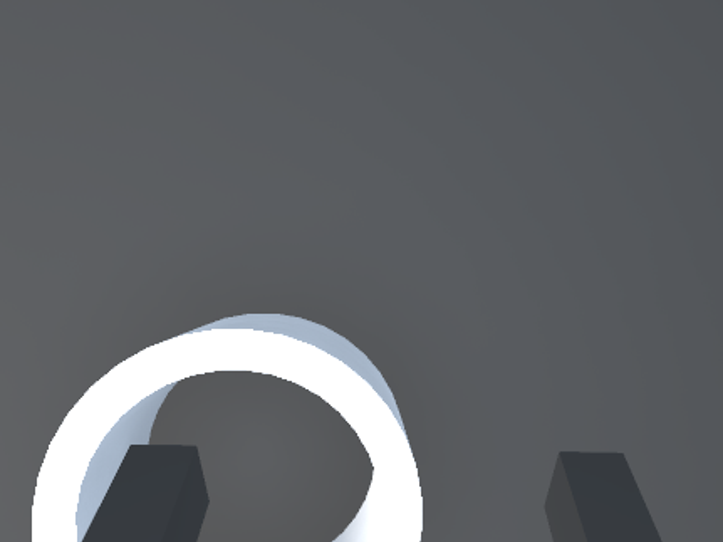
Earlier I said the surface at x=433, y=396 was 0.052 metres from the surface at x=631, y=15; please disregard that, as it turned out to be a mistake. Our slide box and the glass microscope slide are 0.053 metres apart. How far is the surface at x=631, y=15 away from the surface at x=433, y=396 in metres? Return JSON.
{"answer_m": 0.151}

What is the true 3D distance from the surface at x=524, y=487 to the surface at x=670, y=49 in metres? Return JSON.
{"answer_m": 0.163}

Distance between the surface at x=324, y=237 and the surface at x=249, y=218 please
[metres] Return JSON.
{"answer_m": 0.026}

